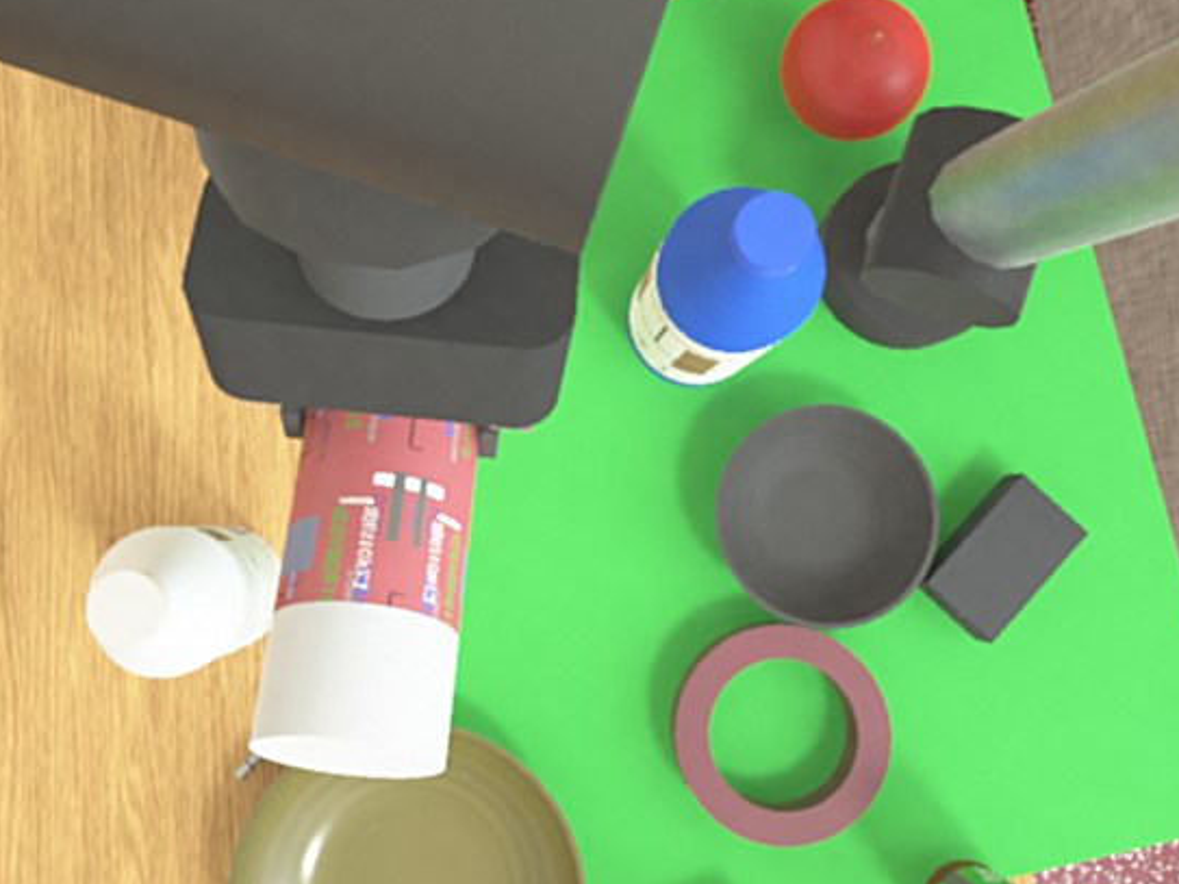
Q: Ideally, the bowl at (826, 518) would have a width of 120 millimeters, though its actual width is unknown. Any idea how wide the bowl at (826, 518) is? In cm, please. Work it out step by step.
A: Depth ≈ 66.5 cm
Opposite edges: (746, 437), (907, 598)
Size in pixels = √((907 − 746)² + (598 − 437)²) = 228 px
Focal length ≈ 1300 px
Real size = depth × size in pixels / focal length = 66.5 × 228 / 1300 = 11.7 cm
